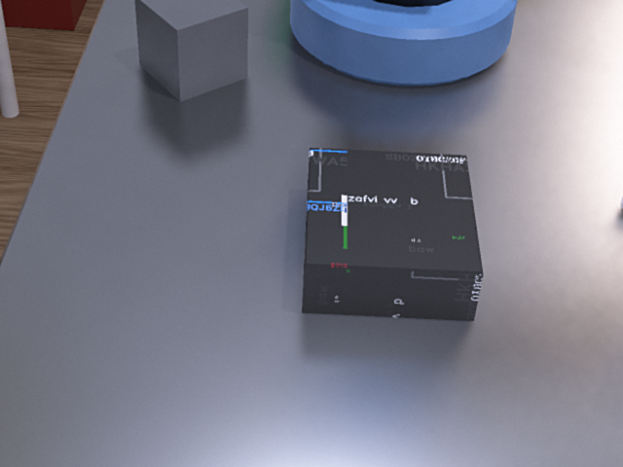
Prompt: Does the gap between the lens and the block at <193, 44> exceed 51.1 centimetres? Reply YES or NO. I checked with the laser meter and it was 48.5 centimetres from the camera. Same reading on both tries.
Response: NO

